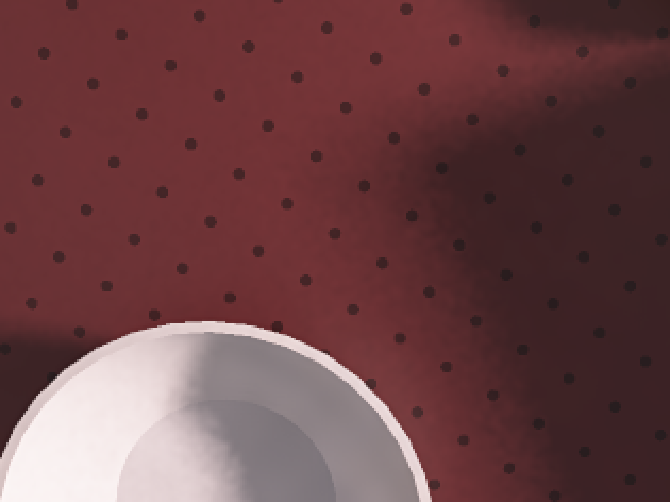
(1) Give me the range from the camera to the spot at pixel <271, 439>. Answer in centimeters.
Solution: 36
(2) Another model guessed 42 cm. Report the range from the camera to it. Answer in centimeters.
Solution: 36
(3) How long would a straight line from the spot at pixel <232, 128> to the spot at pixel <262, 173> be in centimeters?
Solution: 1.6
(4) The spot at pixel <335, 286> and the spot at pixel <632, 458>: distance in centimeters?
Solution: 10.5
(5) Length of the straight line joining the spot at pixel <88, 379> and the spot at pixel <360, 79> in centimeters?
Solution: 11.6
